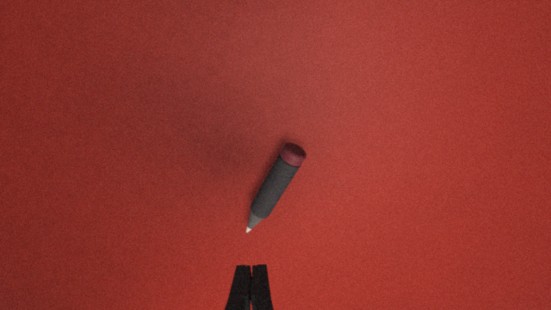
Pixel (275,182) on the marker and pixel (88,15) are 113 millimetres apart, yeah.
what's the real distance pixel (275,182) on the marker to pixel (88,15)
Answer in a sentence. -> That's given as 113 millimetres.
